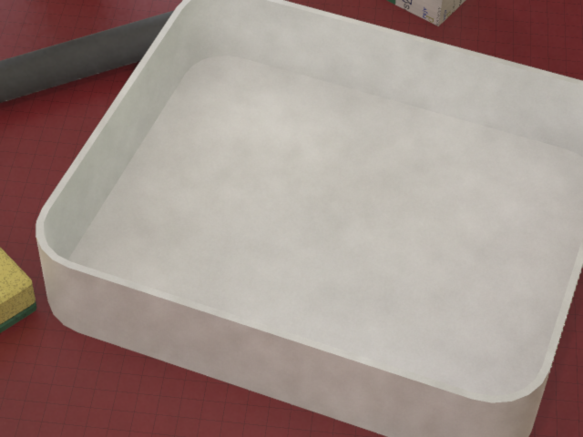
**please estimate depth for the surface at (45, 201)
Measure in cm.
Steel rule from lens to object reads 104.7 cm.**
104.7 cm

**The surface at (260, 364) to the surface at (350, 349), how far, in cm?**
7.9 cm

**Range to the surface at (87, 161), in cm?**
98.7 cm

